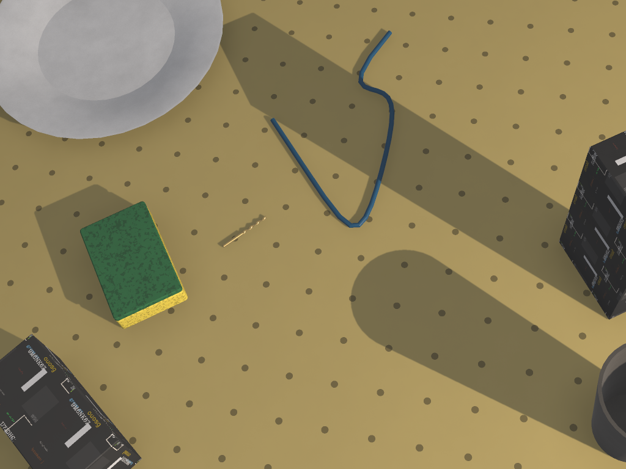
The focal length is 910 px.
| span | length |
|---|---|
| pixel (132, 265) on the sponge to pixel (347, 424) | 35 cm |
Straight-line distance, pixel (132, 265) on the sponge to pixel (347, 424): 35 cm.
